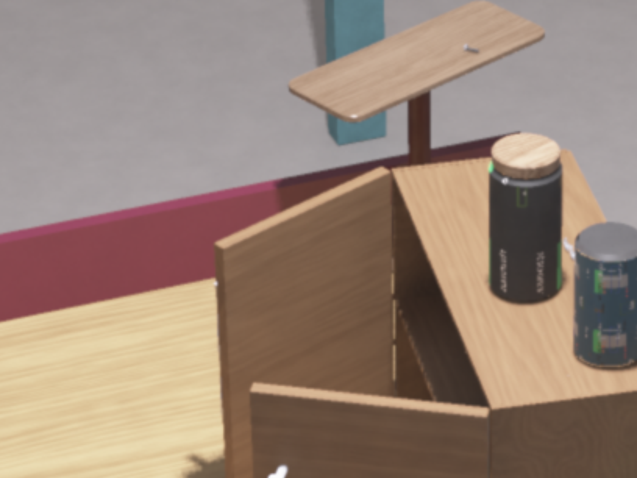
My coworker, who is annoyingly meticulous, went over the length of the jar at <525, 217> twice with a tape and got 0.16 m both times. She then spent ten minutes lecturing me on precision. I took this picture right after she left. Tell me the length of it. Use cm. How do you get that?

Real size = 16.0 cm (from the question)
There's nothing to calculate: the length is 16.0 cm.
